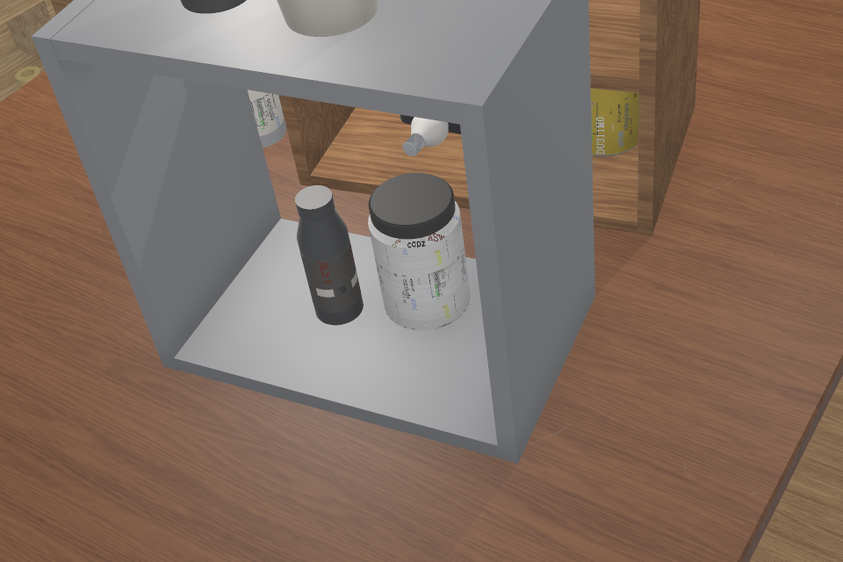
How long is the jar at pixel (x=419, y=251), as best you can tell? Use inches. 5.1
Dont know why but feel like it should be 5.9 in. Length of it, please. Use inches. 5.1
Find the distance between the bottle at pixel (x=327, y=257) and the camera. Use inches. 37
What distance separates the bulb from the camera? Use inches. 44.8
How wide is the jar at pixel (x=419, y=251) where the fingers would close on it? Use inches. 2.8
